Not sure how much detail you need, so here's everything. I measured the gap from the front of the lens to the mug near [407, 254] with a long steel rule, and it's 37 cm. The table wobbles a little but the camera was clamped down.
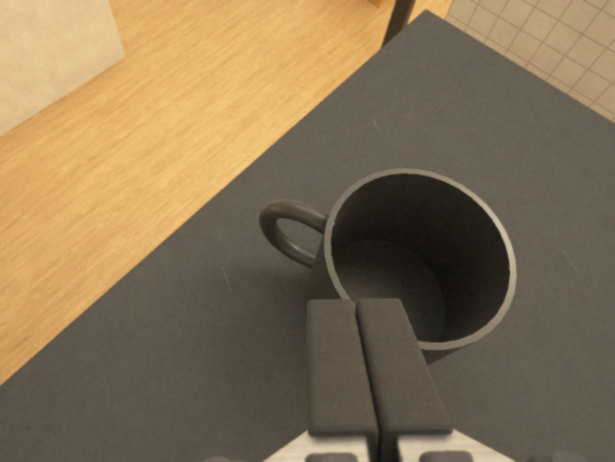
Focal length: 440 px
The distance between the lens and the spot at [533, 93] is 48.1 cm.
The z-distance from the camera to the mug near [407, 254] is 37 cm.
